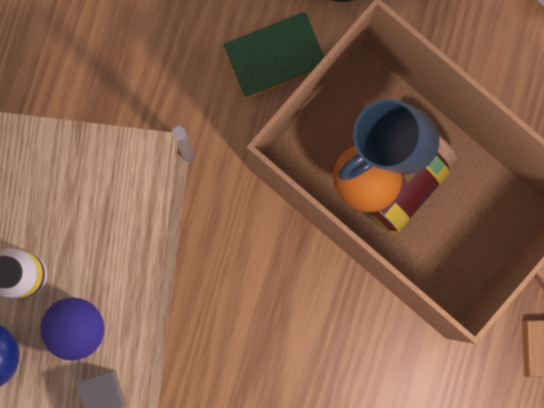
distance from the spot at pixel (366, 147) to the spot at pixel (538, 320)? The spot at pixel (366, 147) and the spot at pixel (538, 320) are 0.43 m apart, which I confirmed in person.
0.43 m
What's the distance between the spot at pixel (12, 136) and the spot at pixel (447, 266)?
0.72 m
